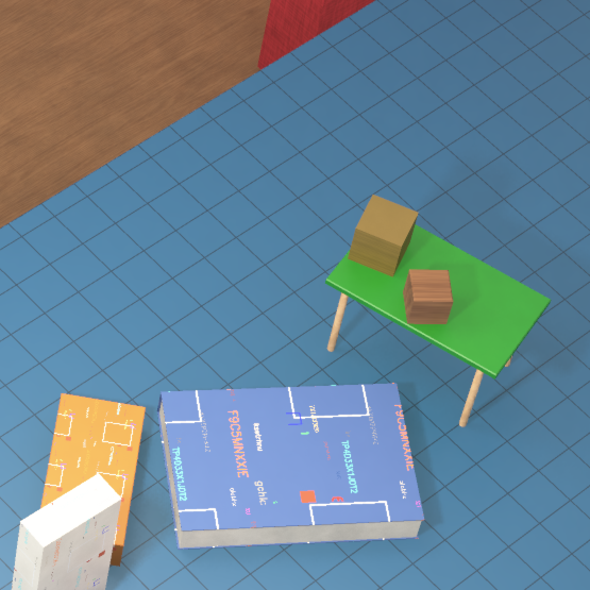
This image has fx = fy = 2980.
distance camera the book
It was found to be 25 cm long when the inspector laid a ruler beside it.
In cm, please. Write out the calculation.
Real span ≈ 25.0 cm (as stated)
Edges: (166, 470), (412, 459)
Span in pixels = sqrt((412 - 166)^2 + (470 - 459)^2) = 246 px
Depth = focal length * real span / span in pixels = 2980 * 25.0 / 246 = 302.8 cm
